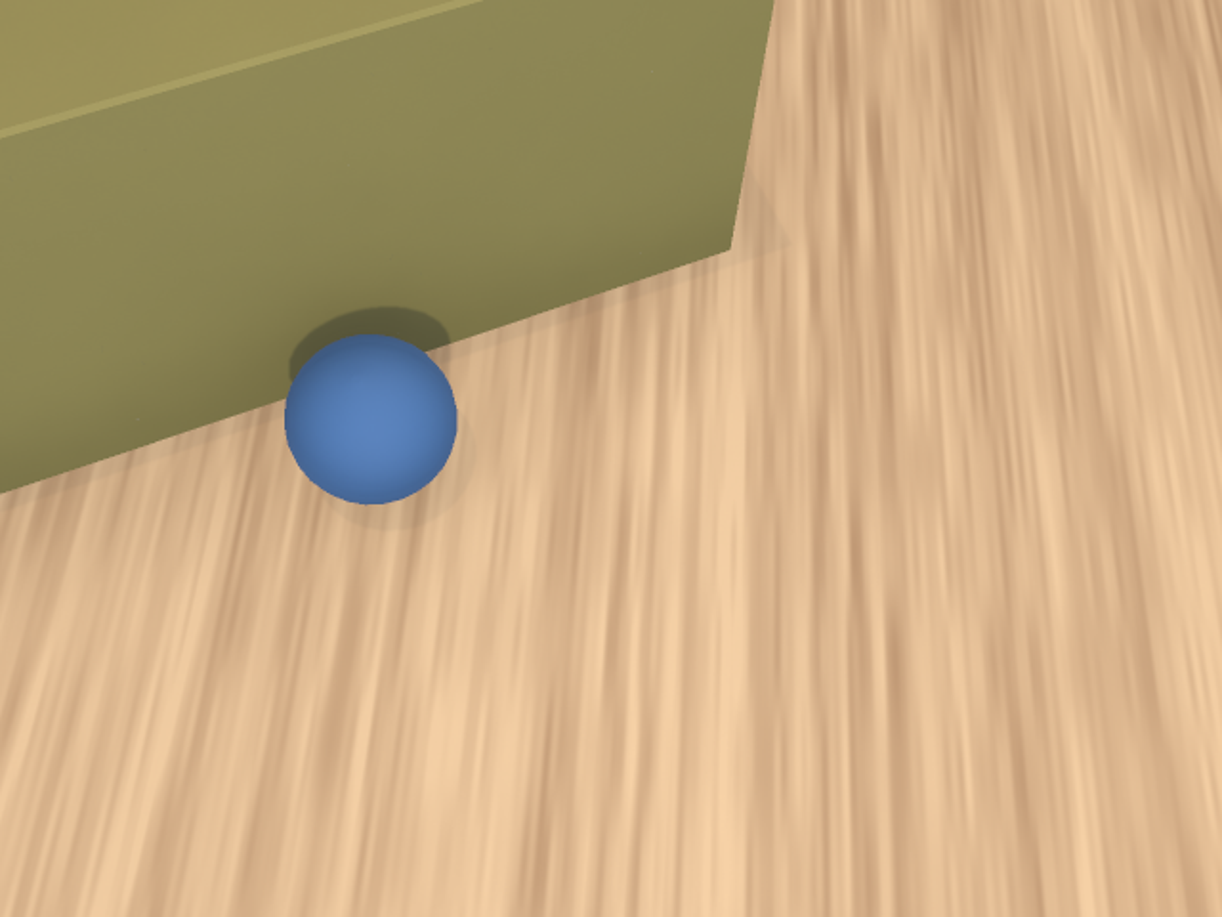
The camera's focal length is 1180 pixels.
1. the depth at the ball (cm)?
Approx. 22.4 cm.
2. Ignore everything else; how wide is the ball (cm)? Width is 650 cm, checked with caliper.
About 3.3 cm, going by the photo. Is 650 cm a typo?
